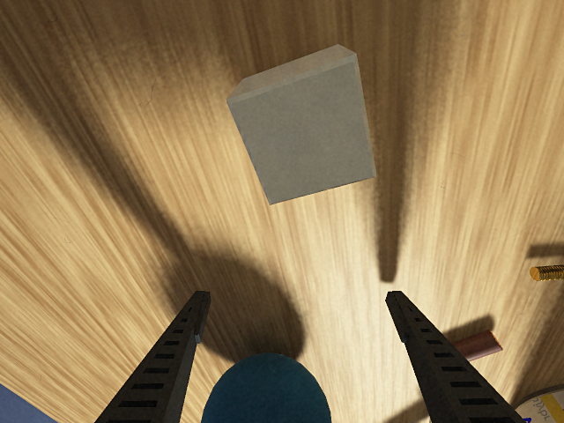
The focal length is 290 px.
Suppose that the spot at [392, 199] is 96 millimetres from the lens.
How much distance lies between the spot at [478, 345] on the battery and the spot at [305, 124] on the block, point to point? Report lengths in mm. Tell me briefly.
Straight line: 136 millimetres.
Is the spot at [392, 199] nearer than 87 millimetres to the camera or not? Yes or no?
No.
